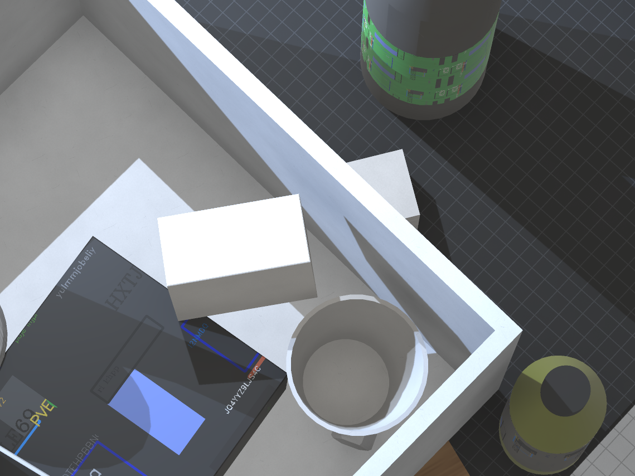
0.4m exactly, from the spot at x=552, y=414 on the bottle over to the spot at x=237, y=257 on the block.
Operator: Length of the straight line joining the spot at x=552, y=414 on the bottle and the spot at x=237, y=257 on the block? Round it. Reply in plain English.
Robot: It comes to 0.4m.
